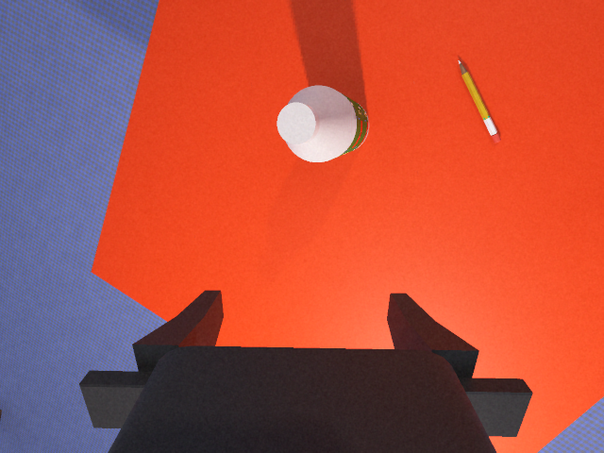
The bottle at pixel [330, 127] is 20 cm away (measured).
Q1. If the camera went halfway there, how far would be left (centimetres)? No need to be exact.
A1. That comes to 10 cm.

